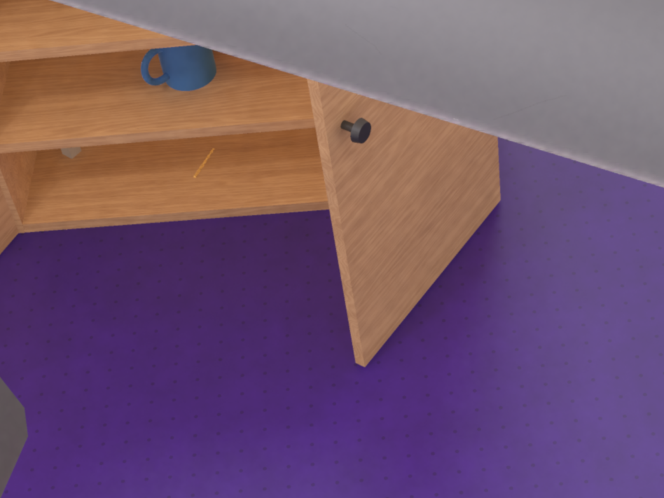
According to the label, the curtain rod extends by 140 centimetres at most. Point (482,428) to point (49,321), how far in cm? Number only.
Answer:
60.2
